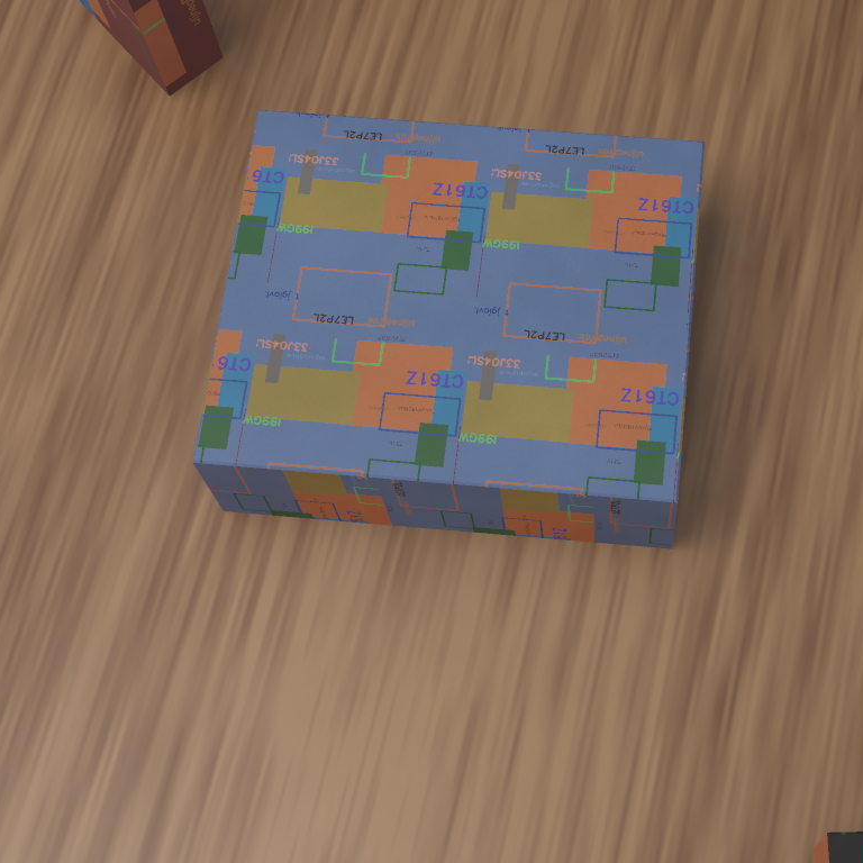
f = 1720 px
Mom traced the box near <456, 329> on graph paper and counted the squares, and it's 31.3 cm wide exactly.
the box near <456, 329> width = 31.3 cm.
